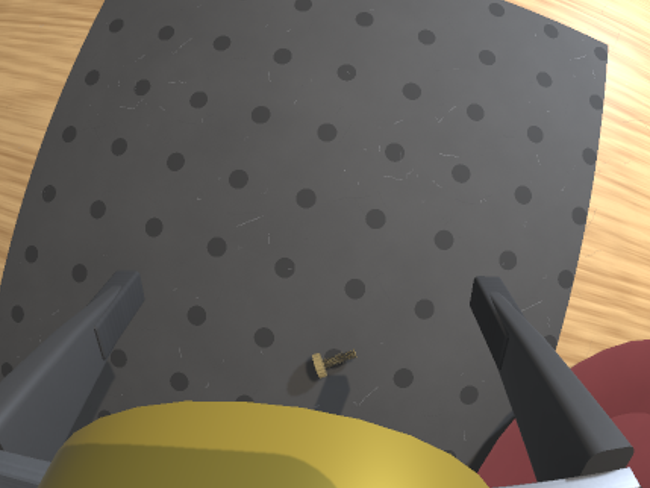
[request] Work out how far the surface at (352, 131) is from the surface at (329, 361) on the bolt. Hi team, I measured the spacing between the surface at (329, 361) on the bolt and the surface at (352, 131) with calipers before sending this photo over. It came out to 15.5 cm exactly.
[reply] Straight line: 15.5 cm.
